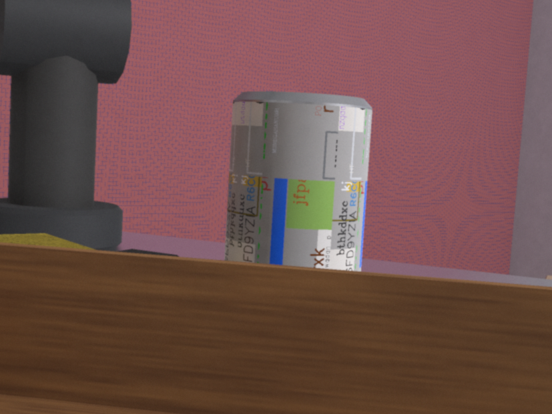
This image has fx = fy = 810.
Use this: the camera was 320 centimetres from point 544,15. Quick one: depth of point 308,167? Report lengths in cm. 28.2
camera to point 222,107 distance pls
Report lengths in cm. 251.6
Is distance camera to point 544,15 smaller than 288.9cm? no
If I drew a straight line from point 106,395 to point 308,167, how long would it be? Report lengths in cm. 10.4
